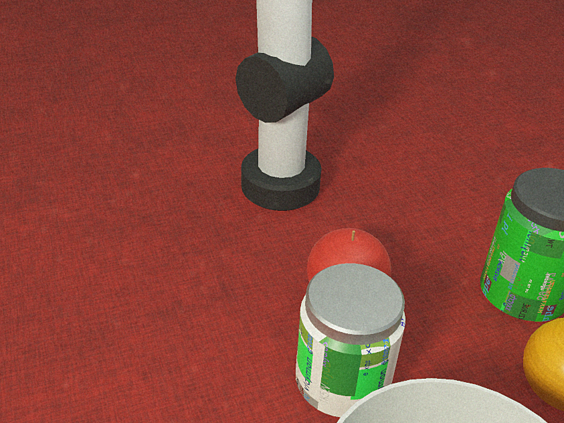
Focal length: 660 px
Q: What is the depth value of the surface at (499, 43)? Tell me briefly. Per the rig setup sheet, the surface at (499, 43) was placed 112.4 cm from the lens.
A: Depth: 112.4 cm.
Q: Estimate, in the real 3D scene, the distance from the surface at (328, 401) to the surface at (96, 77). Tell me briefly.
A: Straight line: 65.7 cm.
